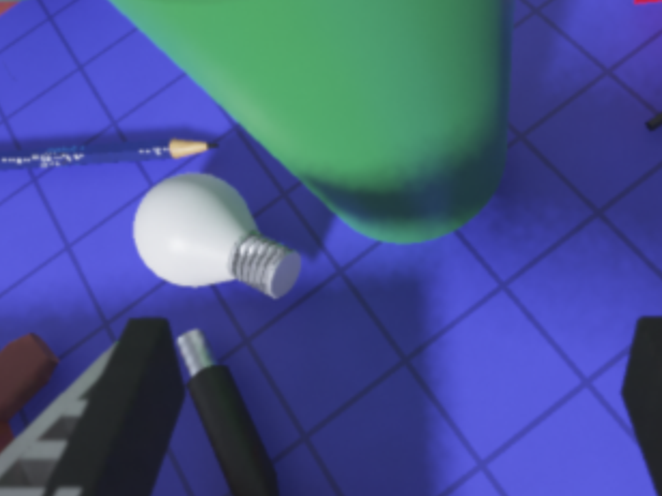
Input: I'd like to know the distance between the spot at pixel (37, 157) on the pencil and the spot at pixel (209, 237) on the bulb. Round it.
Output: 4 inches
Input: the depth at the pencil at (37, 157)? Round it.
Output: 10 inches
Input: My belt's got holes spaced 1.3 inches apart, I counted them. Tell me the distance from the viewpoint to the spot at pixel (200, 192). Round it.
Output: 7 inches
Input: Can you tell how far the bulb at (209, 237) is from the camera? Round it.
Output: 7 inches
